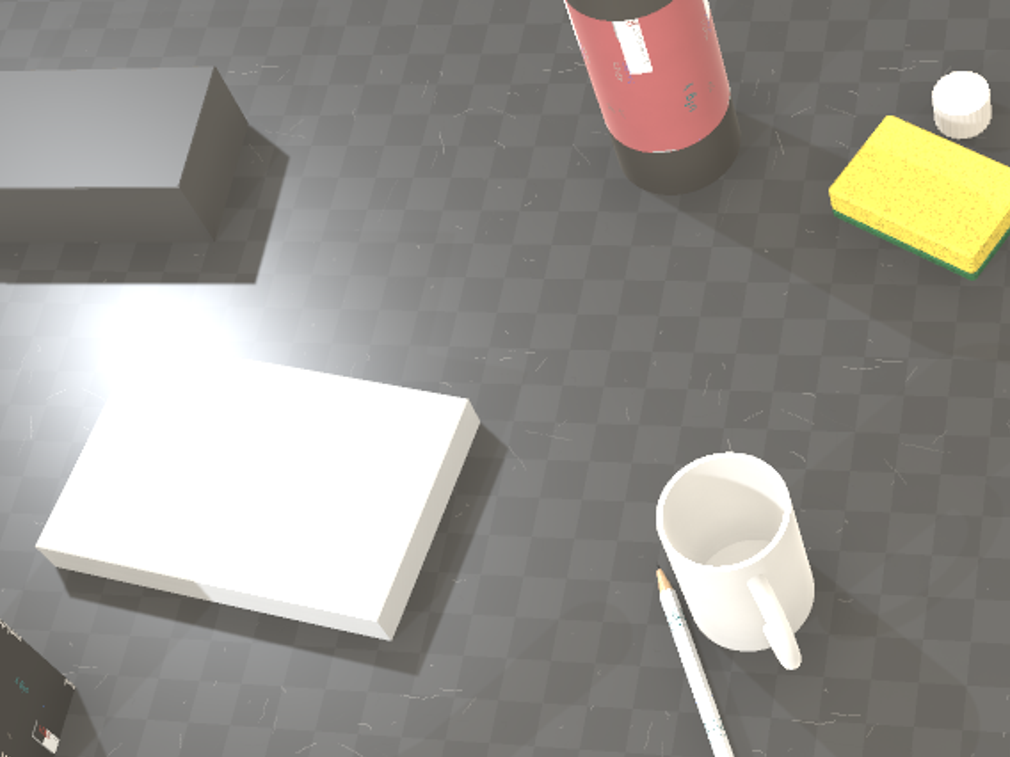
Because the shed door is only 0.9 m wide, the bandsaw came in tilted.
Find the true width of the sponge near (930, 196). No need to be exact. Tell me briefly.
Close to 0.07 m.
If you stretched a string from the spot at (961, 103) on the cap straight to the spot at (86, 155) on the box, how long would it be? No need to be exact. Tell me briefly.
That's roughly 0.53 m.
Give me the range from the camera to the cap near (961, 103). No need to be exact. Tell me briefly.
It's about 1.17 m away.
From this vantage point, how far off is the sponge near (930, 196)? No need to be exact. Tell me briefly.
The depth is 1.14 m.
